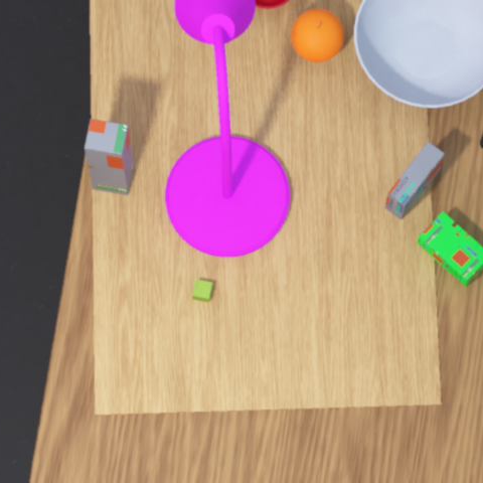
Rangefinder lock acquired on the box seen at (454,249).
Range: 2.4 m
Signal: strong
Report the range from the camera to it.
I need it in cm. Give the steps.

Distance = 240.0 cm (your figure)
So the depth is 240.0 cm.
